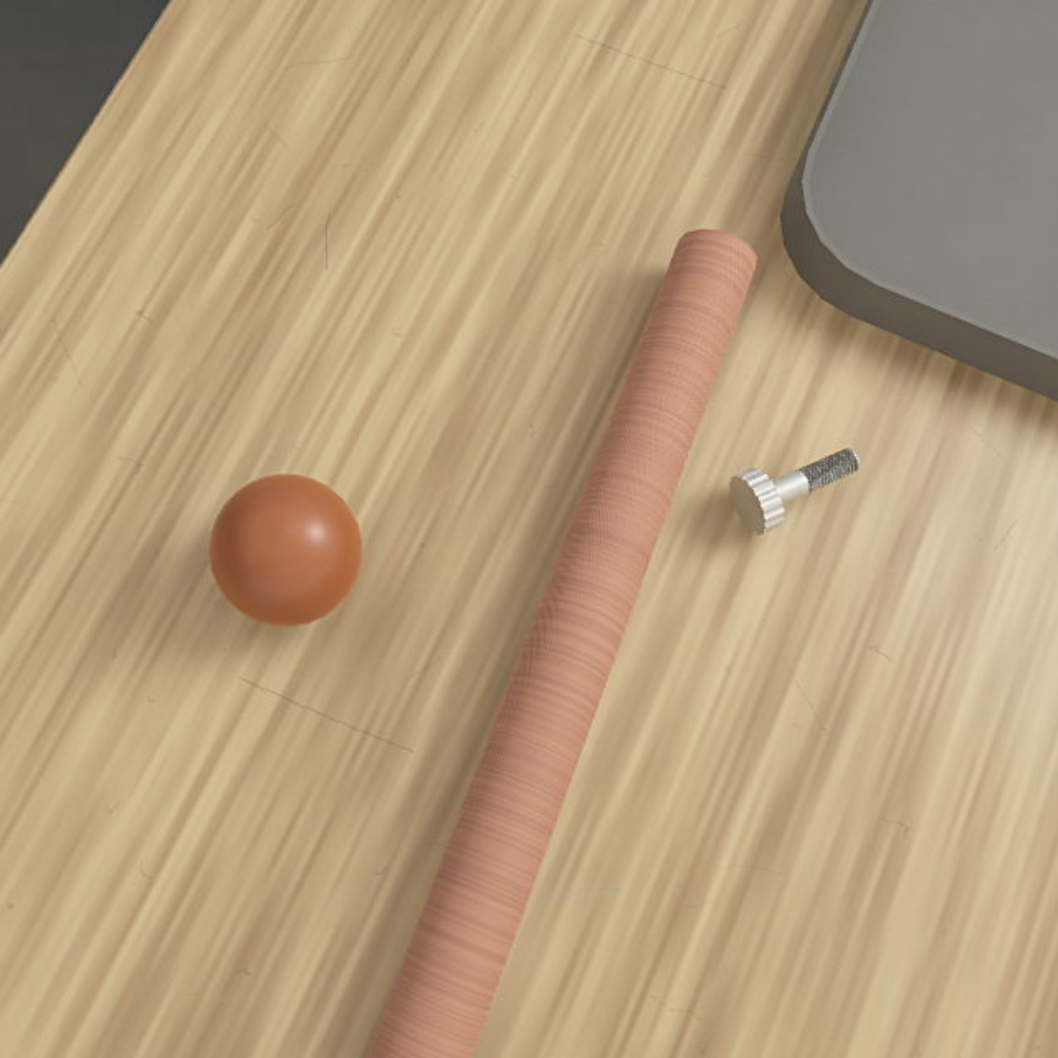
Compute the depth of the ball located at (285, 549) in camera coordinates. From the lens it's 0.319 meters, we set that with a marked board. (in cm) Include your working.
Distance from the camera = 31.9 cm (your figure)
No estimate is needed, so the answer is 31.9 cm.
